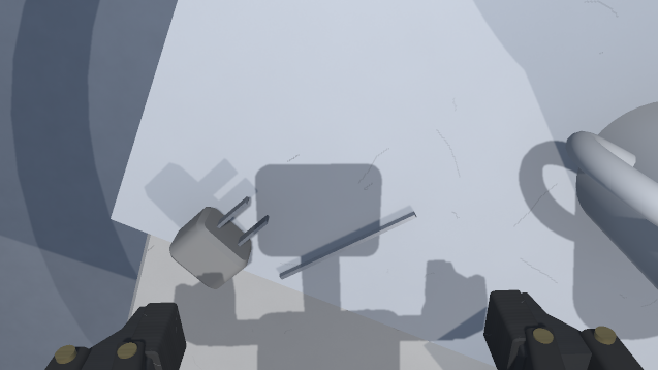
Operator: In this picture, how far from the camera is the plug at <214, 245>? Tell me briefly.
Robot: Along the camera's viewing axis, the plug at <214, 245> is 20.9cm out.
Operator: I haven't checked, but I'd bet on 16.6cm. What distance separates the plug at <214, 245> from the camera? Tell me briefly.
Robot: The camera sees the plug at <214, 245> at a depth of 20.9cm.
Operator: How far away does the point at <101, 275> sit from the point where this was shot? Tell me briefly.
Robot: The distance between the lens and the point at <101, 275> is 126.2cm.
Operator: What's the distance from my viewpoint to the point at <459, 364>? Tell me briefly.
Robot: The distance from the camera to the point at <459, 364> is 27cm.
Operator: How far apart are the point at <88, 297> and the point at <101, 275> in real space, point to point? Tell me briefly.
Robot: The 3D distance between the point at <88, 297> and the point at <101, 275> comes to 9cm.
